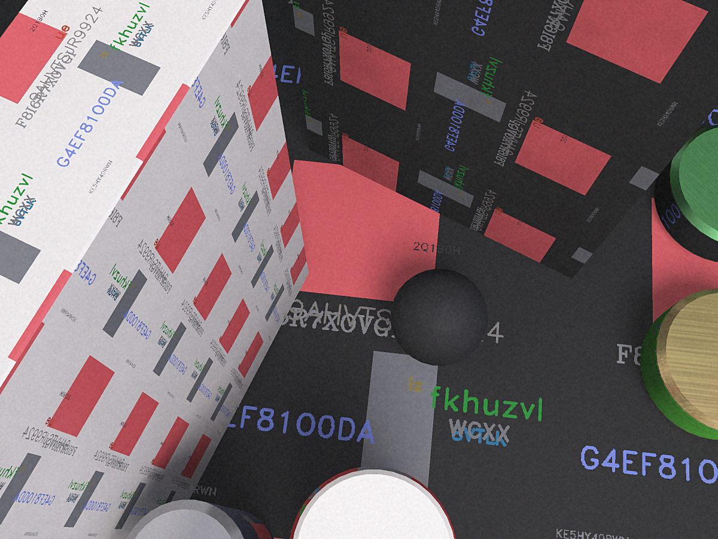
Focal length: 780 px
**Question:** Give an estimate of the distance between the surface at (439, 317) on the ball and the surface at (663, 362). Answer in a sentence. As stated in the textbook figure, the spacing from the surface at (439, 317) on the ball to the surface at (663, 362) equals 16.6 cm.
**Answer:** In the real scene, the surface at (439, 317) on the ball and the surface at (663, 362) are separated by 16.6 cm, point to point.

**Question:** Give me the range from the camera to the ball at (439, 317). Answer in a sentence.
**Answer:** The ball at (439, 317) has a depth from the camera of 53.4 cm.

